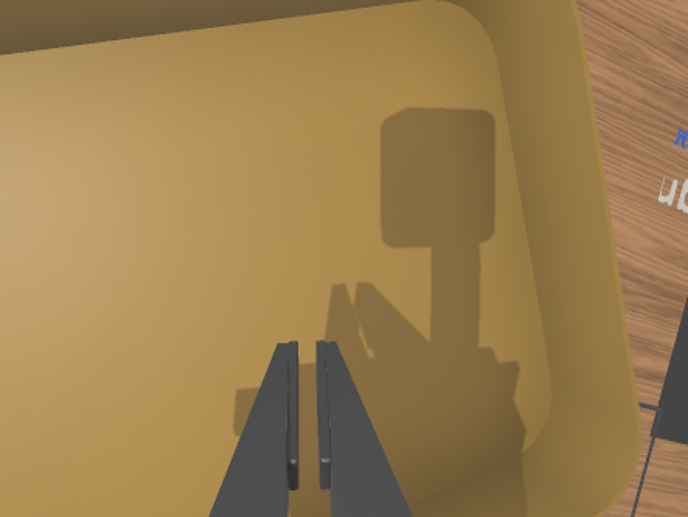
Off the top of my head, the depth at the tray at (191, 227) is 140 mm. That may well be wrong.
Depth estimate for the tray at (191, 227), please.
169 mm
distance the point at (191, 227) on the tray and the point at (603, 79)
201 mm
